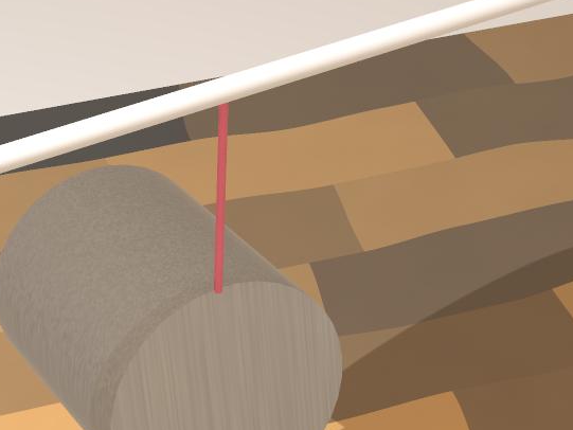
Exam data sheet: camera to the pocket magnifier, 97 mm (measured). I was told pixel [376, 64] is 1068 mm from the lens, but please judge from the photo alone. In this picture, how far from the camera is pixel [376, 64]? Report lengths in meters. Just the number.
0.908
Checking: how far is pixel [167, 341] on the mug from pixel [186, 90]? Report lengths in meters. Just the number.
0.086
